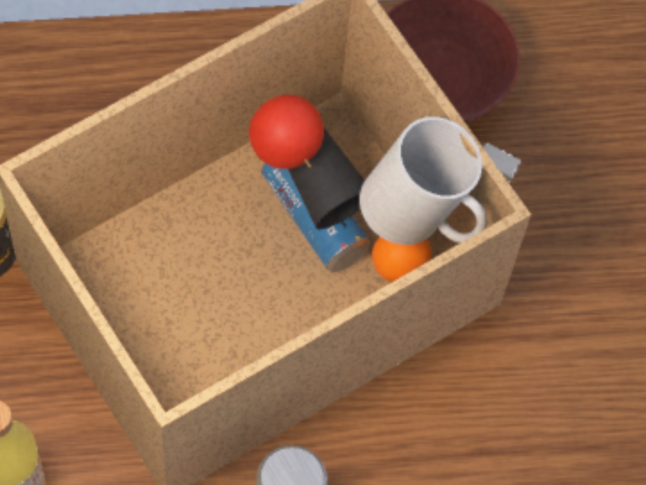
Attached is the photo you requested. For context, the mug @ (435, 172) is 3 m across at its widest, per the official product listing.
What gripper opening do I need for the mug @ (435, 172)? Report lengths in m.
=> Roughly 0.11 m. The 3 m figure must have the wrong number or unit.
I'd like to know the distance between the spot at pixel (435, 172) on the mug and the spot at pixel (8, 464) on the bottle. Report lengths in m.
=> about 0.51 m
